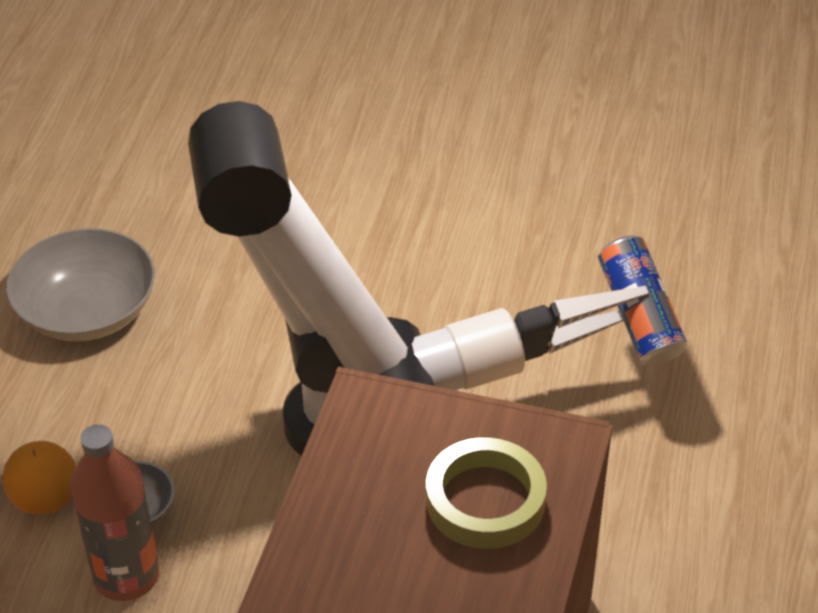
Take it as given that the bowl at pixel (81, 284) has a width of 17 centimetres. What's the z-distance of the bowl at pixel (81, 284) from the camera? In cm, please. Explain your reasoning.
Physical span = 17.0 cm (as stated)
Edges: (7, 284), (152, 284)
Span in the image = 152 − 7 = 145 px
Focal length ≈ 1720 px
Distance from the camera = focal length × physical span / span in the image = 1720 × 17.0 / 145 = 201.7 cm
